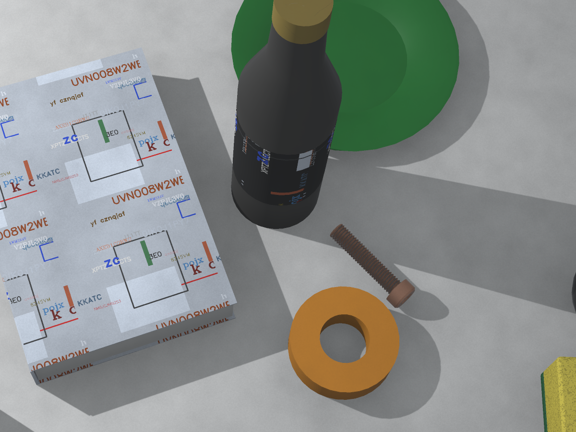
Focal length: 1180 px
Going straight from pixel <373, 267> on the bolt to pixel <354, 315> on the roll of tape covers 0.038 m.
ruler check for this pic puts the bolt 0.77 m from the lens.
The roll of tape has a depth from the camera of 0.751 m.
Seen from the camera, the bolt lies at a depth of 0.77 m.
